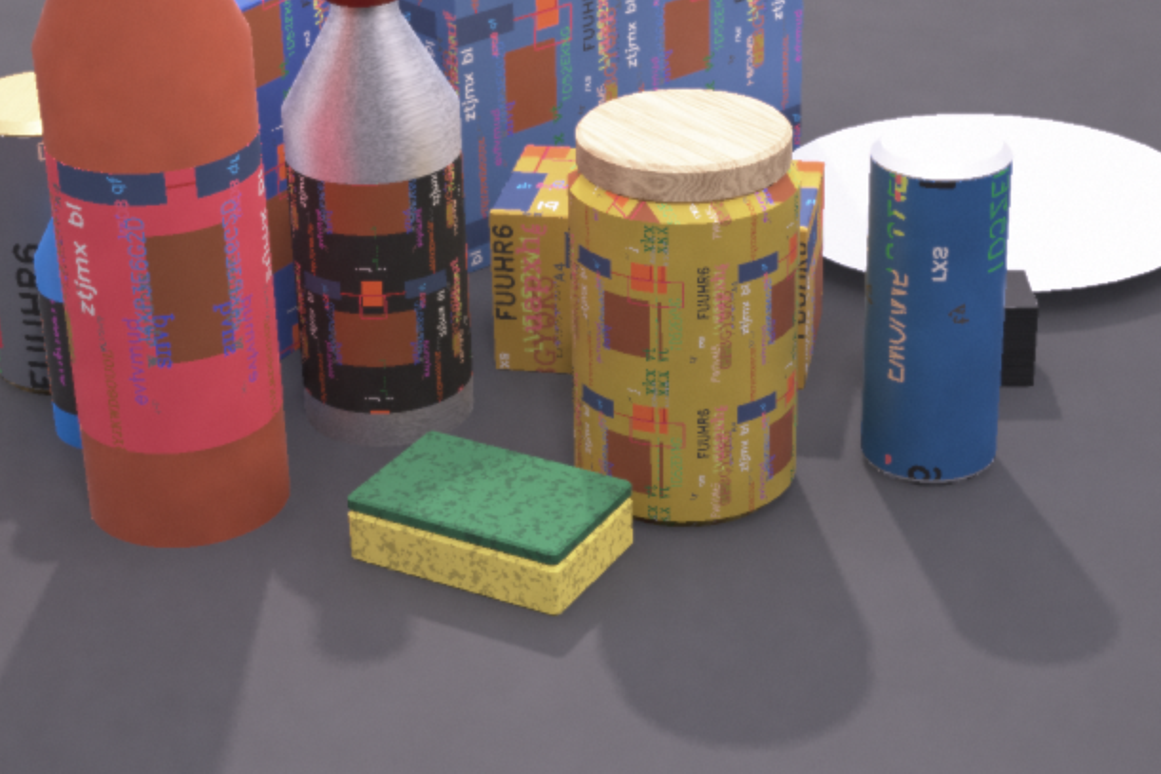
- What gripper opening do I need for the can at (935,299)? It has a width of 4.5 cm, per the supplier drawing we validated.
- 4.5 cm.
